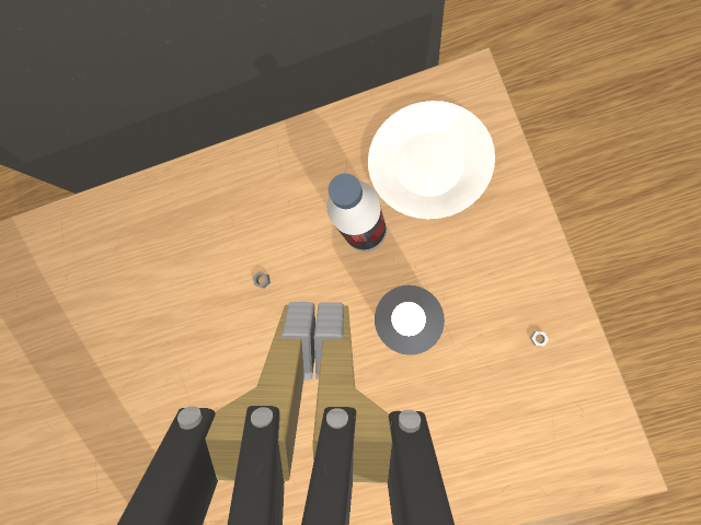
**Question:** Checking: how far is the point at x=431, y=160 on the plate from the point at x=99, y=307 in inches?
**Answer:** 19.8 inches

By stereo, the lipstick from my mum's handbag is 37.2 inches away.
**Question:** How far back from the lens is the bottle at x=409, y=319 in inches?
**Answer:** 13.7 inches

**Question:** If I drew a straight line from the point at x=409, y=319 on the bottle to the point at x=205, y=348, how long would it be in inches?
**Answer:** 12.2 inches

